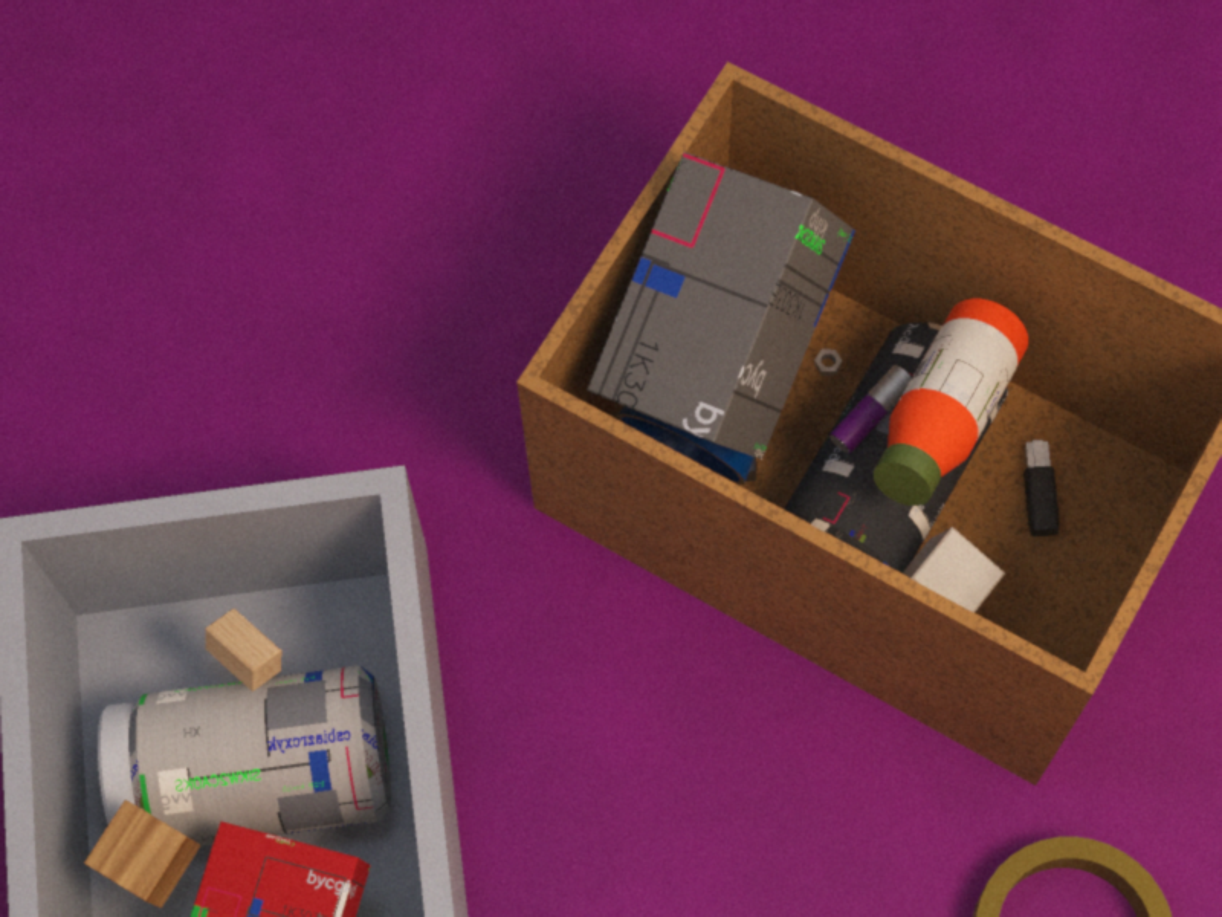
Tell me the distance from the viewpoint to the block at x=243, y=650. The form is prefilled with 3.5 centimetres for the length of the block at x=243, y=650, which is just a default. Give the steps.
Physical size ≈ 4.0 cm
Edges: (213, 622), (273, 676)
Apparent size = √((273 − 213)² + (676 − 622)²) = 81 px
Focal length ≈ 2370 px
Depth = focal length × physical size / apparent size = 2370 × 4.0 / 81 = 117.0 cm
